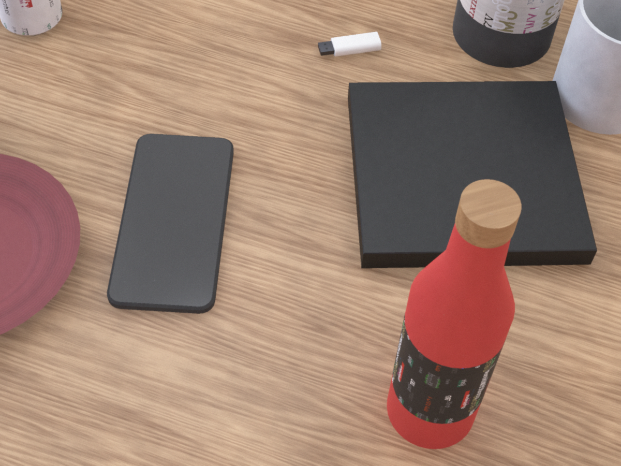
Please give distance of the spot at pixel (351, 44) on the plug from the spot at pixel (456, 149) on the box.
14.7 cm.
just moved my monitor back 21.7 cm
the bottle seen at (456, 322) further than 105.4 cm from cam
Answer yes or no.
No.
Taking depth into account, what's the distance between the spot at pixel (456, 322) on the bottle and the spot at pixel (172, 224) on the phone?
28.3 cm.
